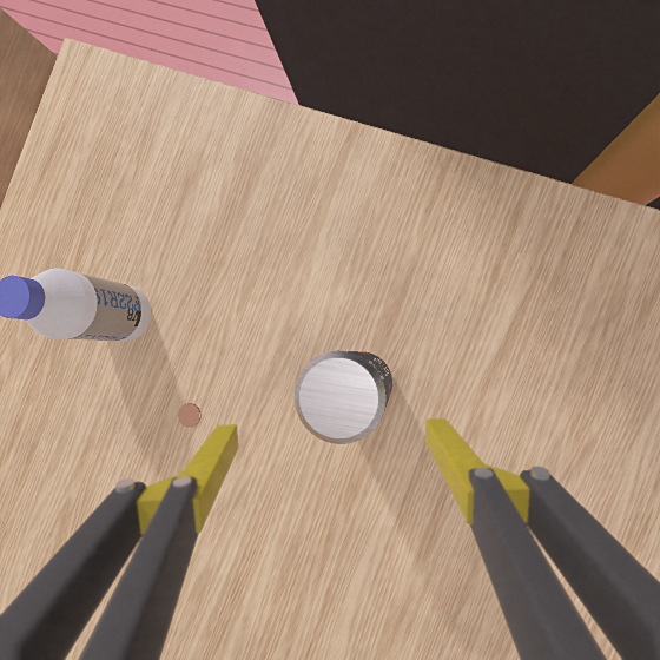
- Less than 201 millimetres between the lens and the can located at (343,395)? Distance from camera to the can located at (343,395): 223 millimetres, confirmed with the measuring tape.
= Nope
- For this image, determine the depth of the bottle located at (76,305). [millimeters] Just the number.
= 301
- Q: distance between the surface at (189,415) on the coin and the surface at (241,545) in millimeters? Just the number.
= 118
